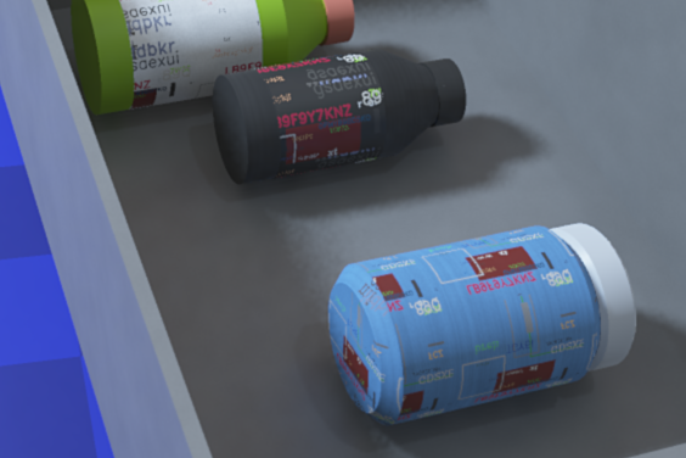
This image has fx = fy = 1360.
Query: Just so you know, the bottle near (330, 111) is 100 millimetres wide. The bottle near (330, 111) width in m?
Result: 0.1
